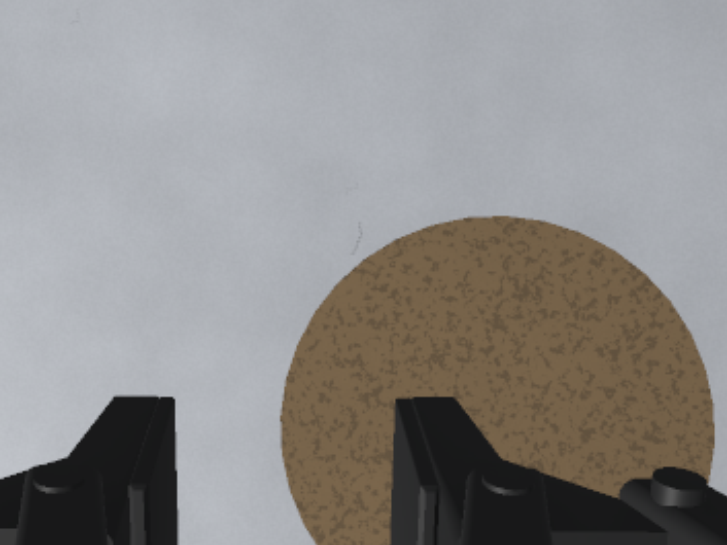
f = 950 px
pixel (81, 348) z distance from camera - 21.7 cm
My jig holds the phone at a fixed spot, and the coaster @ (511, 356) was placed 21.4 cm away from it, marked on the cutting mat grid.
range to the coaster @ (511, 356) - 21.4 cm
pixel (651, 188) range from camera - 21.8 cm
